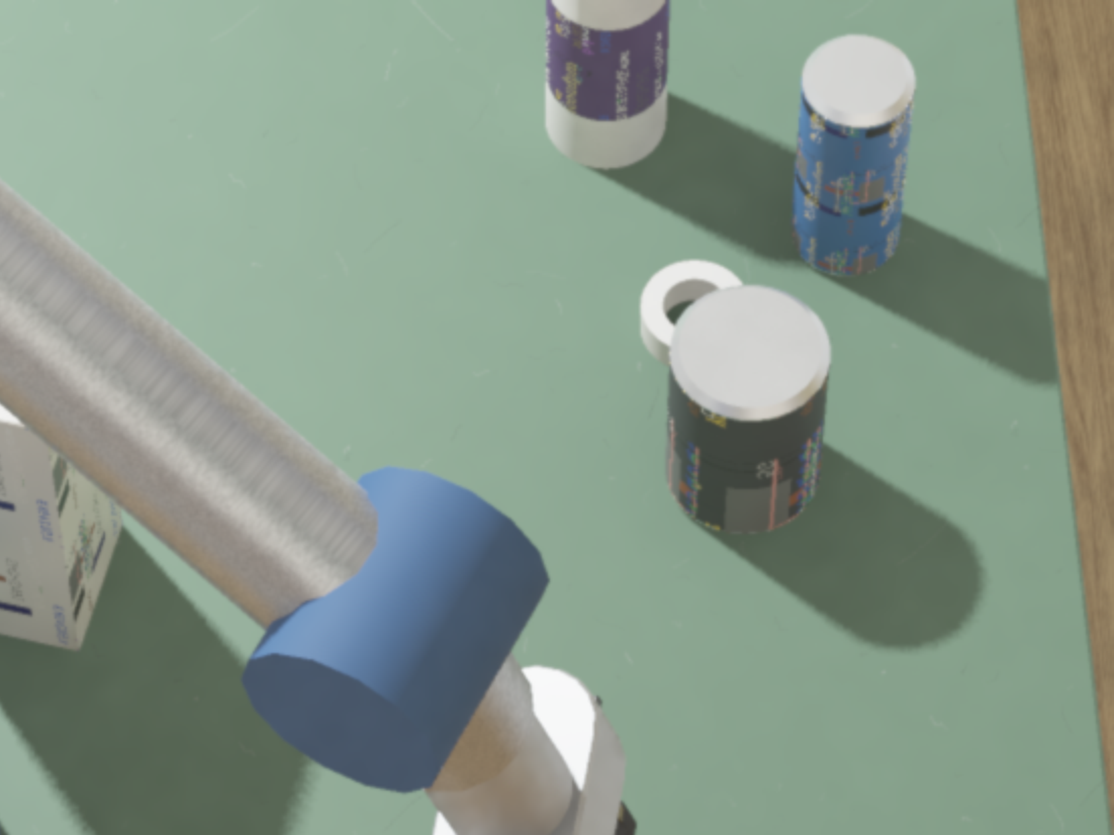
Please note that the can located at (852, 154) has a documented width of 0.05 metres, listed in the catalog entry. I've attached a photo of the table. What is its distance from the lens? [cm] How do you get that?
Real span: about 5.0 cm (your figure)
Endpoints: (796, 149), (907, 161)
Apparent span = sqrt((907 - 796)^2 + (161 - 149)^2) = 112 px
Focal length: about 5240 px
Depth = focal length * real span / apparent span = 5240 * 5.0 / 112 = 233.9 cm
